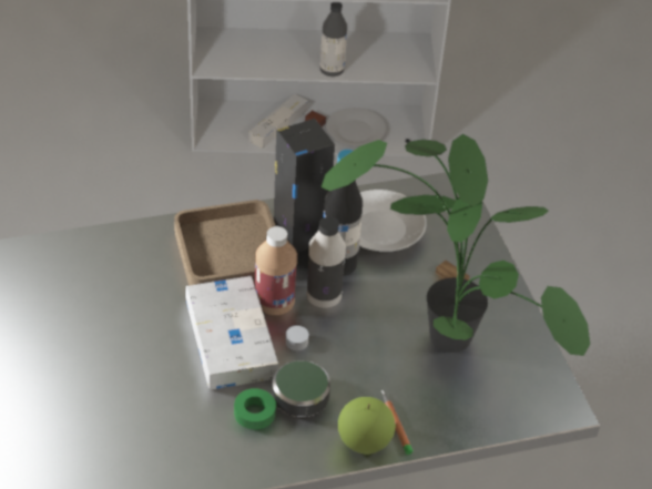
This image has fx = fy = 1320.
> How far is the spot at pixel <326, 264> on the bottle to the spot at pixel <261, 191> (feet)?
4.7 ft
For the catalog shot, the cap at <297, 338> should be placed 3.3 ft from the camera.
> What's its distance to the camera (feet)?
6.6 ft
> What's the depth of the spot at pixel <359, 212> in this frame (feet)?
6.7 ft
